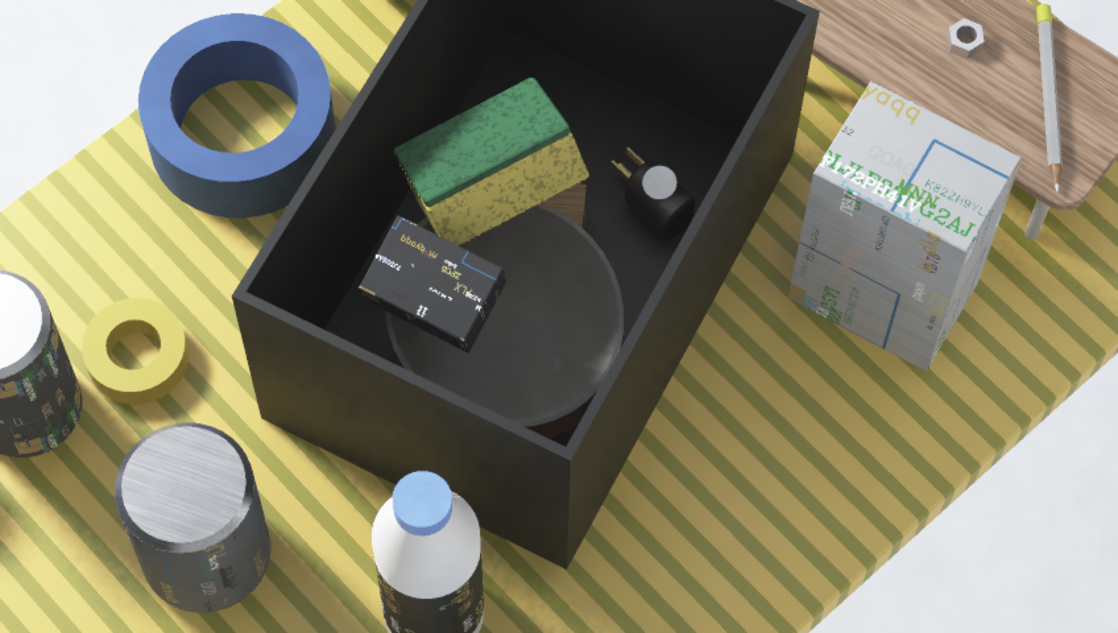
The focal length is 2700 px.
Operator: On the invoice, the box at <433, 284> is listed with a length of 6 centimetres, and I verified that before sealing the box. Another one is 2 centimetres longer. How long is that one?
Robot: 8 centimetres
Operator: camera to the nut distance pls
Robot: 139 centimetres
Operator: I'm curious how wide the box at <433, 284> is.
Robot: 4 centimetres
